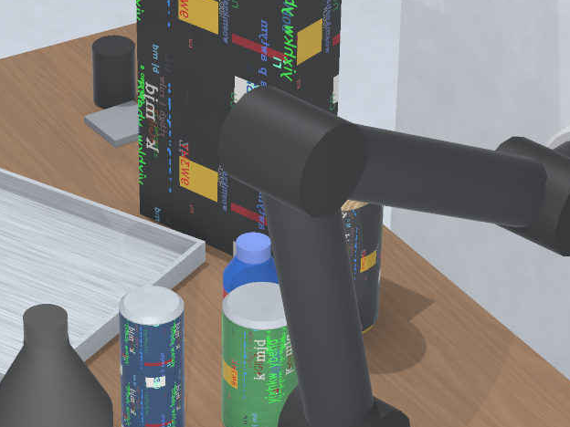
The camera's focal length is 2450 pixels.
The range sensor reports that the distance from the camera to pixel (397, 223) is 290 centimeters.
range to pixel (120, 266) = 216 centimeters
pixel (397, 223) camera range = 290 centimeters
